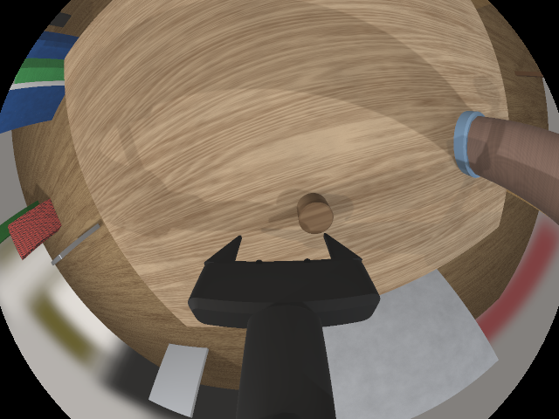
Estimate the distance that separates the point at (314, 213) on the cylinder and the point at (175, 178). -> about 146 millimeters
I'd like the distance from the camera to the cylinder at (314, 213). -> about 157 millimeters
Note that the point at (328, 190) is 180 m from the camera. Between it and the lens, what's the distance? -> About 176 millimeters, going by the photo. Is 180 m a typo?
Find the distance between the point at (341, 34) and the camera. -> about 110 millimeters
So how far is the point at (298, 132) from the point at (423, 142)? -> about 141 millimeters
